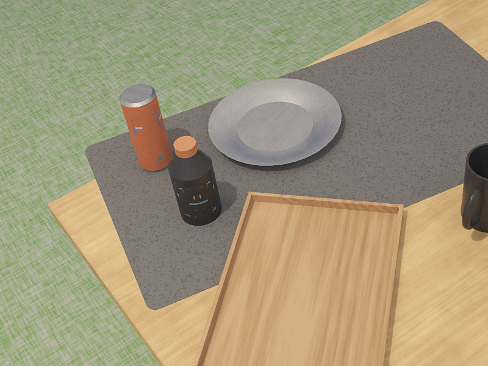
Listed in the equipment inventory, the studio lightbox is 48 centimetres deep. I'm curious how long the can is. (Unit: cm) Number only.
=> 13.9
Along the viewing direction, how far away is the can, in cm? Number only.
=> 108.9
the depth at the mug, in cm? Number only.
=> 93.1
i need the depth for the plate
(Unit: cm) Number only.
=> 119.6
